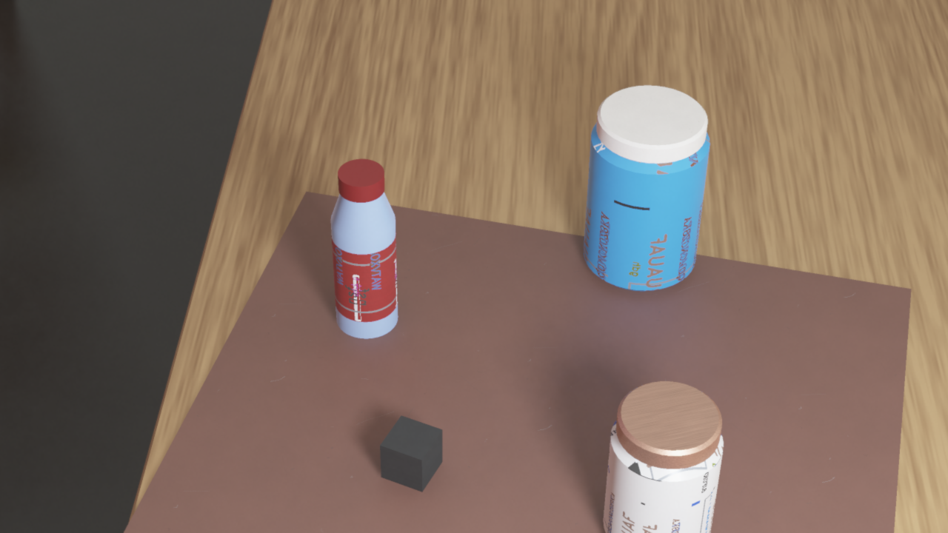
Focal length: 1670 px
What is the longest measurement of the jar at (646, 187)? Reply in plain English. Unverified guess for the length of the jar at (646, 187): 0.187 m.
About 0.142 m.
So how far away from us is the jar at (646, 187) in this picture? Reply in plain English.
That's 1.109 m.
